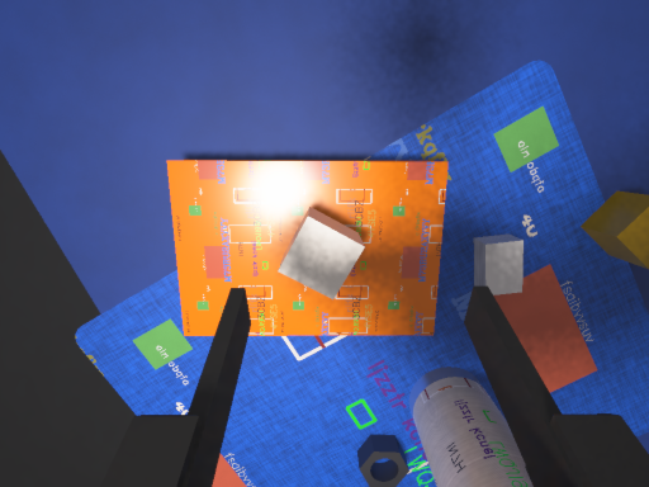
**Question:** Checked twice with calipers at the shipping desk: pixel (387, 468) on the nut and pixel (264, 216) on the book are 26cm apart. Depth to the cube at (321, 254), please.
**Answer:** 21.9cm.

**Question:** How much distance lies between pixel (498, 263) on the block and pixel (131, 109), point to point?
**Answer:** 29.3cm.

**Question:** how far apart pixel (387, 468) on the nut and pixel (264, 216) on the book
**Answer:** 26cm.

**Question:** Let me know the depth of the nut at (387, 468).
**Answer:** 33.5cm.

